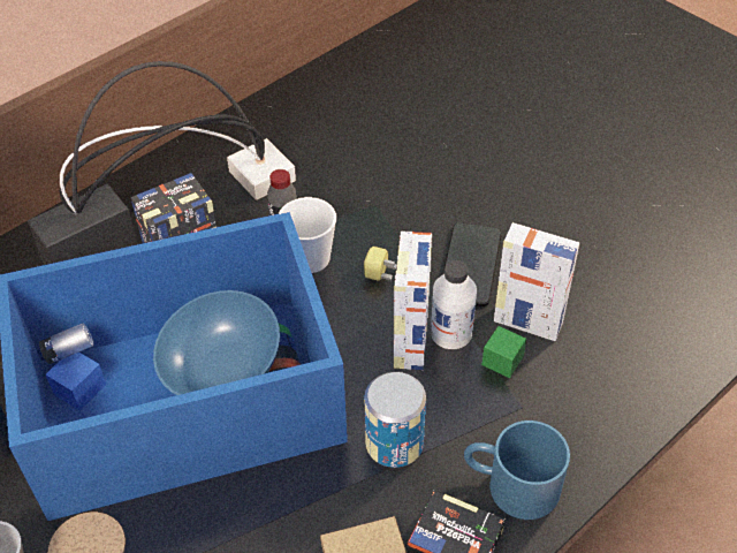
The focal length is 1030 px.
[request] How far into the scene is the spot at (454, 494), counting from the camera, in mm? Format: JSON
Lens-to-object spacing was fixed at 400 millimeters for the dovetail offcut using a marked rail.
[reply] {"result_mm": 1272}
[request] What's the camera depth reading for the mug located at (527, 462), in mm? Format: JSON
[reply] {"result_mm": 1296}
